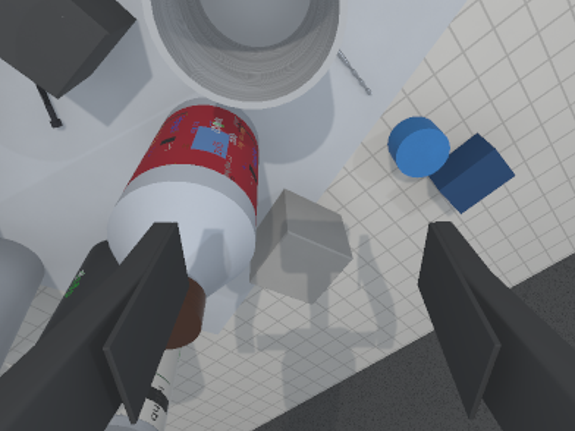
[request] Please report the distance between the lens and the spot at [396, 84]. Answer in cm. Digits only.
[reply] 25
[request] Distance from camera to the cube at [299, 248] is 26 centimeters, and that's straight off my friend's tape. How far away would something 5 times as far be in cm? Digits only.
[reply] 130
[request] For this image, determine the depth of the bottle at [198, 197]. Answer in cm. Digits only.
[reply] 16.3
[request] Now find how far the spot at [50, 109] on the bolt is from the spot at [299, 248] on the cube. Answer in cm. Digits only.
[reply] 18.4
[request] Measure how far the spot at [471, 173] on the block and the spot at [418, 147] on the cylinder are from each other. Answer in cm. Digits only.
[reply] 4.6
